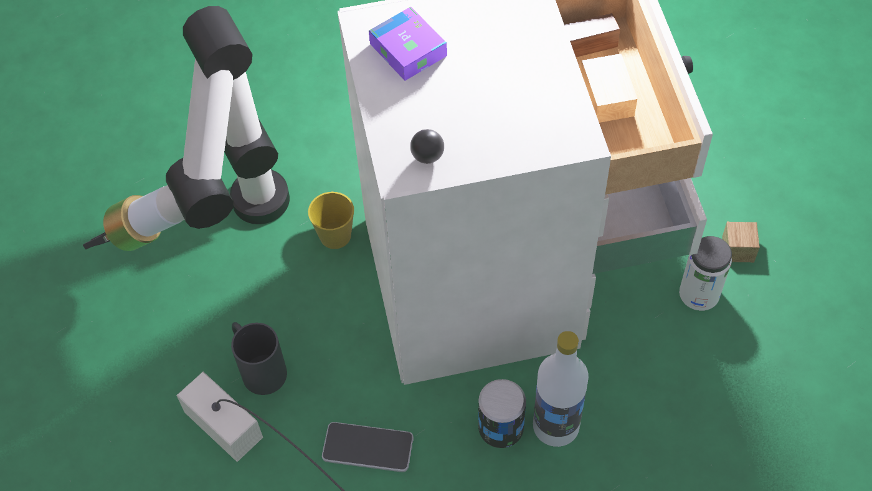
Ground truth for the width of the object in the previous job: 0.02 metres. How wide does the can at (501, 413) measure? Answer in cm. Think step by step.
Distance from the camera ≈ 196.0 cm
Opposite edges: (478, 413), (524, 413)
Apparent size = 524 - 478 = 46 px
Focal length ≈ 1260 px
Physical size = distance from the camera × apparent size / focal length = 196.0 × 46 / 1260 = 7.2 cm
